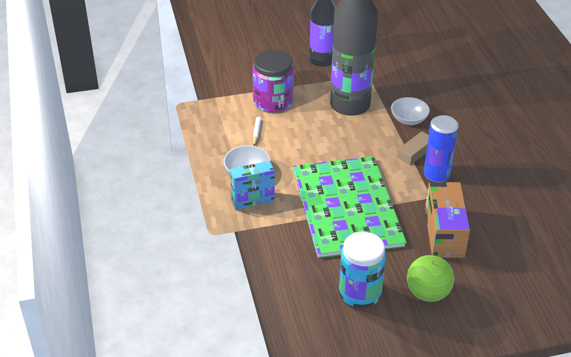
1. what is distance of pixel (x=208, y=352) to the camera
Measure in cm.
~253 centimeters
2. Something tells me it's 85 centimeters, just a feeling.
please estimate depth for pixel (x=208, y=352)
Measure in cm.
~253 centimeters
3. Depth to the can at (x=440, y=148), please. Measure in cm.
~181 centimeters
